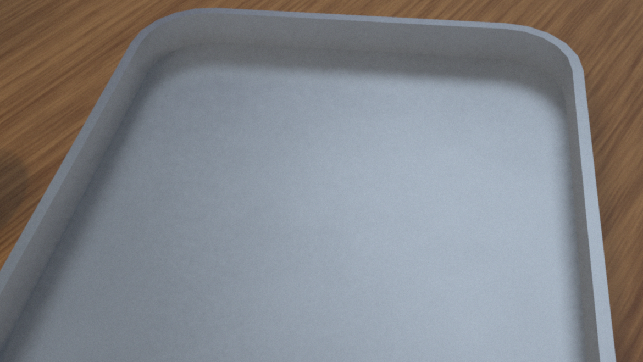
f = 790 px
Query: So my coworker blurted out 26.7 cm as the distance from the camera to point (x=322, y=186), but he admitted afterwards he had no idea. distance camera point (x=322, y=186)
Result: Approx. 35.5 cm.
